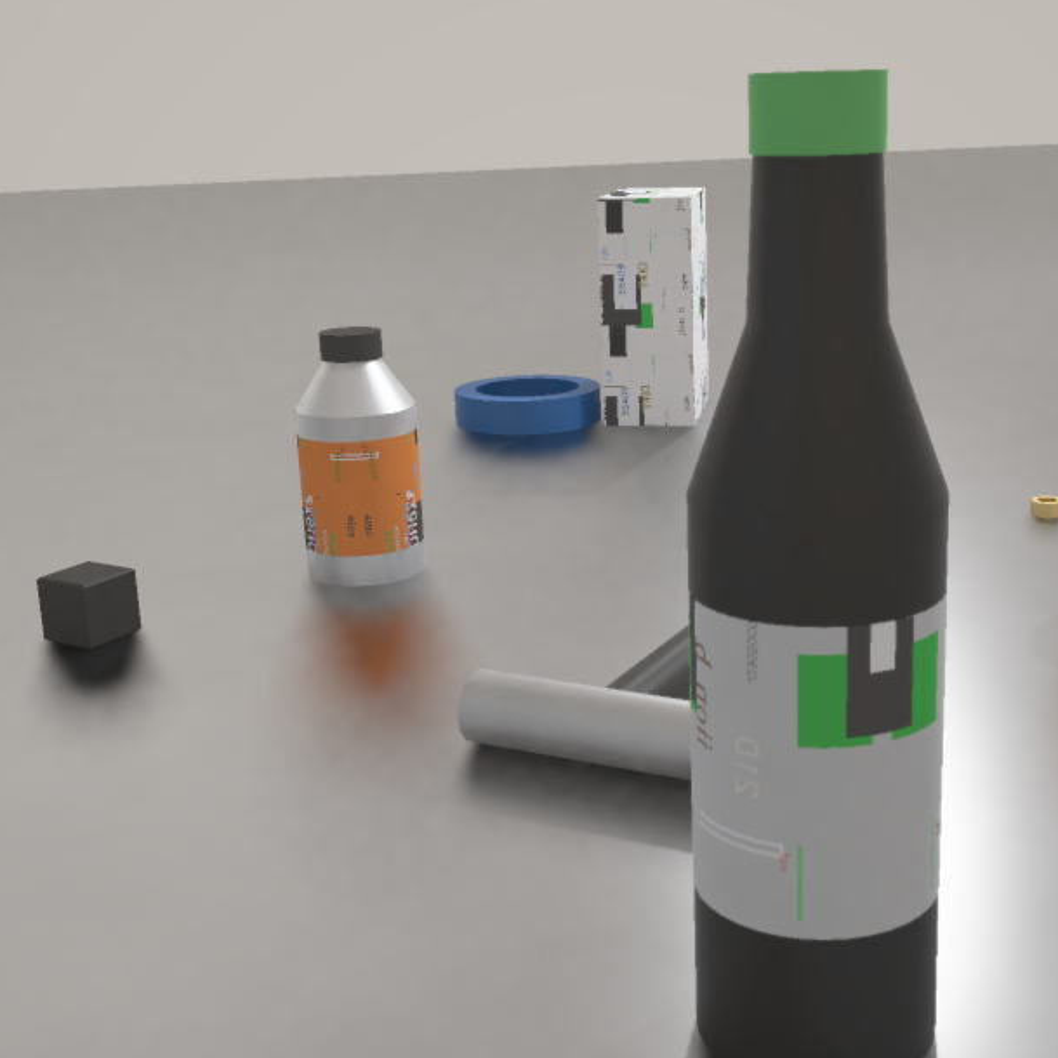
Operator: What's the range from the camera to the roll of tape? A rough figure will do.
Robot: 1.09 meters
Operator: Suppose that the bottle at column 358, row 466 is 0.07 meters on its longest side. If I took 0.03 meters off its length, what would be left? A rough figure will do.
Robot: 0.04 meters
